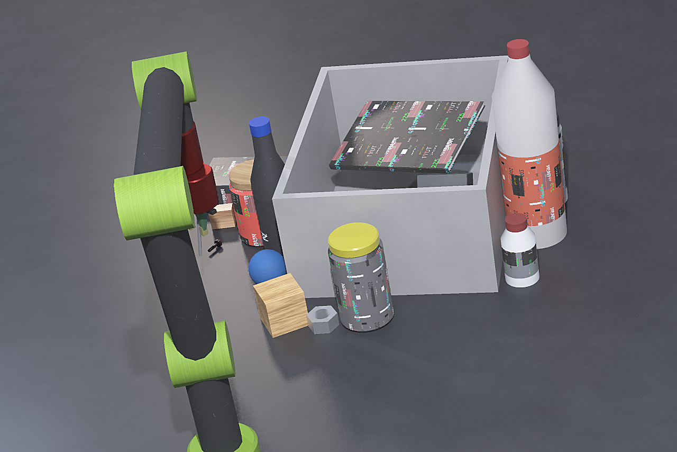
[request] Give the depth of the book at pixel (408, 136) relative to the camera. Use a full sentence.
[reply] The distance from the camera to the book at pixel (408, 136) is 2.44 m.
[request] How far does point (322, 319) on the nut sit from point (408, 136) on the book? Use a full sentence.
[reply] The direct distance between point (408, 136) on the book and point (322, 319) on the nut works out to 0.36 m.
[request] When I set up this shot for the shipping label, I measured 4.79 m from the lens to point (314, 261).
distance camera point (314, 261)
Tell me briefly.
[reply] The depth of point (314, 261) is 4.79 m.
